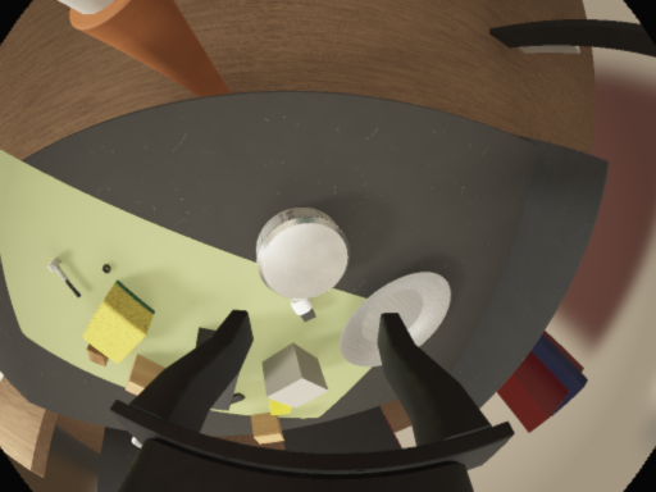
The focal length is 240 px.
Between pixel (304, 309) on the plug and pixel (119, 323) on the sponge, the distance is 0.205 m.
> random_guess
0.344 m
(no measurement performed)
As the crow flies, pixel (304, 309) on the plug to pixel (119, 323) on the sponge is 0.205 m.
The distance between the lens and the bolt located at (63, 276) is 0.15 m.
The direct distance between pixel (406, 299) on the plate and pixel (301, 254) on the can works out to 0.189 m.
